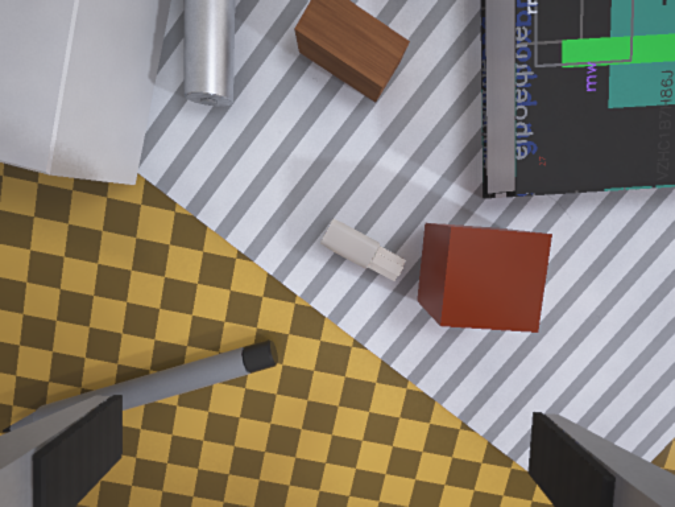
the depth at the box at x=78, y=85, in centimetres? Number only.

12.6

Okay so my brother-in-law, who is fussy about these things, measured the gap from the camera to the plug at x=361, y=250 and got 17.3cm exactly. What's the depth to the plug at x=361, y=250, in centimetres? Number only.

17.3

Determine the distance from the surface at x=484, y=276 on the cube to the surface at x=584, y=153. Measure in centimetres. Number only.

6.4

